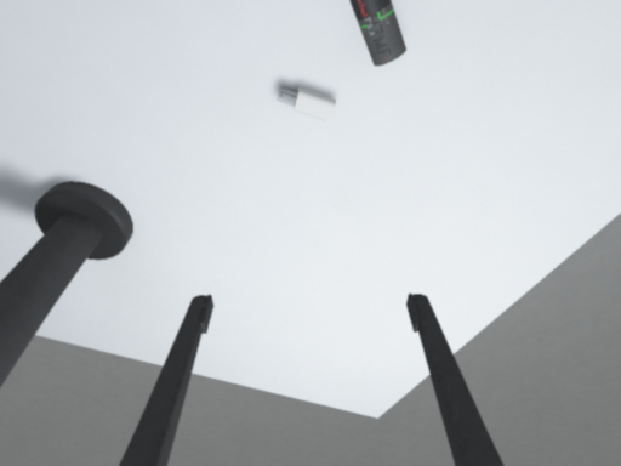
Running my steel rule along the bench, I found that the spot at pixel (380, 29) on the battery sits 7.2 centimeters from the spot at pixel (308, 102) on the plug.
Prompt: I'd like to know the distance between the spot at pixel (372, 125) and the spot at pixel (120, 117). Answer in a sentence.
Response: It comes to 21.4 centimeters.

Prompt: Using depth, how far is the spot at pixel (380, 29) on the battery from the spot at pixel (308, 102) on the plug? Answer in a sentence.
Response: It comes to 7.2 centimeters.

